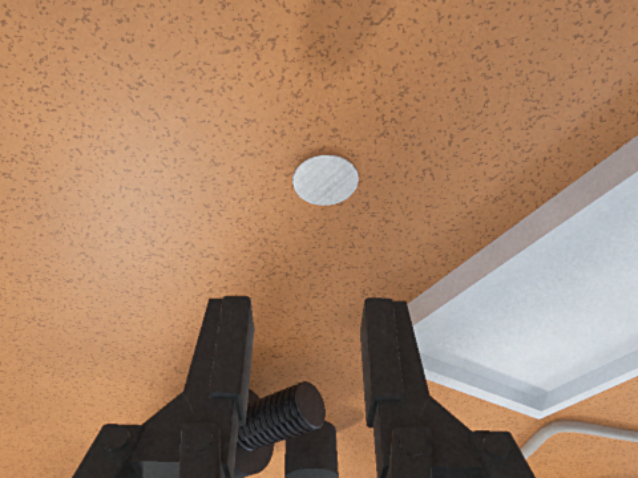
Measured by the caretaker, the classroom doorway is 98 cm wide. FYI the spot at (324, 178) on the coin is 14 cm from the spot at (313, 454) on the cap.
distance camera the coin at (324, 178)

12.9 cm

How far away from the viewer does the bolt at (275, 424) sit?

18.3 cm

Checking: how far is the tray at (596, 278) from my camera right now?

16.1 cm

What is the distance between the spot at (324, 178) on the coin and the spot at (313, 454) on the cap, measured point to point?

14 cm

